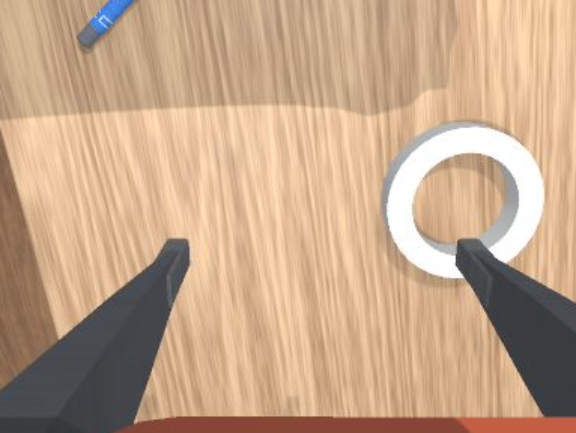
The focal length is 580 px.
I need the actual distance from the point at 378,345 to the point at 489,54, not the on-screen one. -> 0.235 metres.
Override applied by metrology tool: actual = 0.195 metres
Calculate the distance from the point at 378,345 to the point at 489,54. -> 0.195 metres.
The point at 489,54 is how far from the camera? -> 0.335 metres.
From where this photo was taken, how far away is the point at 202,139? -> 0.344 metres.
